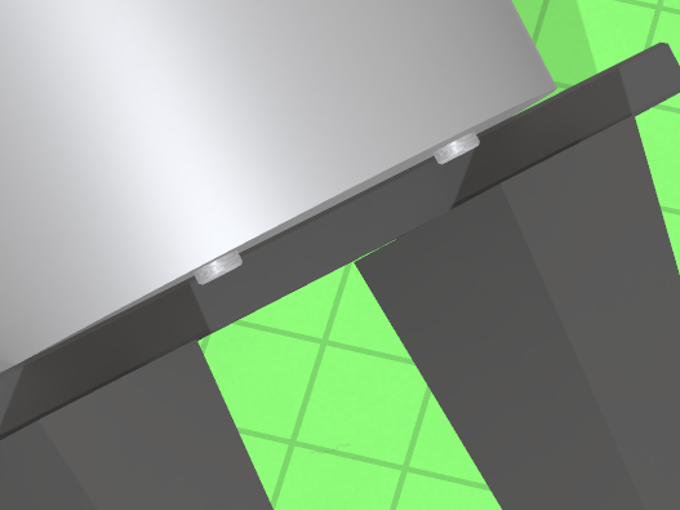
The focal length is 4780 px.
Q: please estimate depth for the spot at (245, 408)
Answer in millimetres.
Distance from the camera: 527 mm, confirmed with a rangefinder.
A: 527 mm
